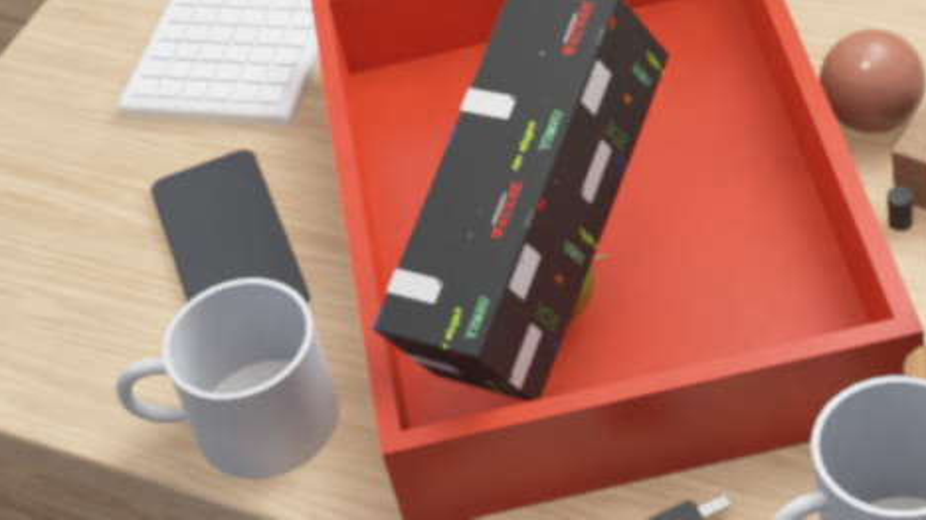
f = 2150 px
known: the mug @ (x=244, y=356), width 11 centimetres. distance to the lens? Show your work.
Physical size = 11.0 cm (given)
Opposite edges: (176, 318), (319, 452)
Apparent size = sqrt((319 - 176)**2 + (452 - 318)**2) = 196 px
Distance = focal length * physical size / apparent size = 2150 * 11.0 / 196 = 120.7 cm
